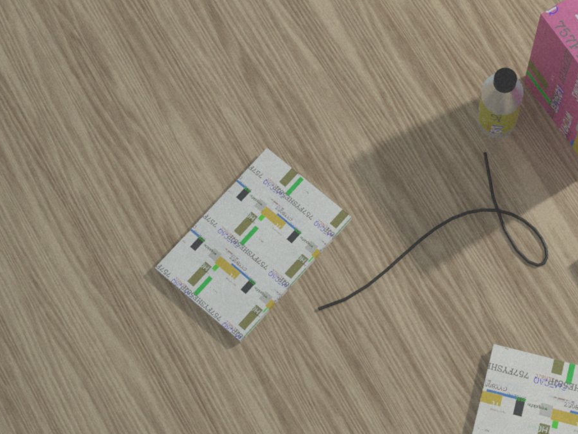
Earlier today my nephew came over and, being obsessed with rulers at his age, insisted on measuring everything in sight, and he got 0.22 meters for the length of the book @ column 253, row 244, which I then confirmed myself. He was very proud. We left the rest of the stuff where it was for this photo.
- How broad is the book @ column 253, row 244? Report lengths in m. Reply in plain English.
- 0.15 meters
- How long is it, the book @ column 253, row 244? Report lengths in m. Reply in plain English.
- 0.22 meters.
